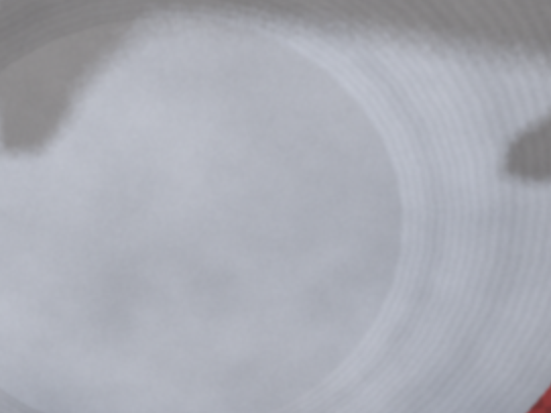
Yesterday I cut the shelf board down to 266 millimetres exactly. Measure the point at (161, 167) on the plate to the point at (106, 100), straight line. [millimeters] About 23 millimetres.
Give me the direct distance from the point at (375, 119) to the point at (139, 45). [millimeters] About 61 millimetres.
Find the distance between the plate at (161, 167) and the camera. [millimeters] About 184 millimetres.
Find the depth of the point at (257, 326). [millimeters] About 213 millimetres.
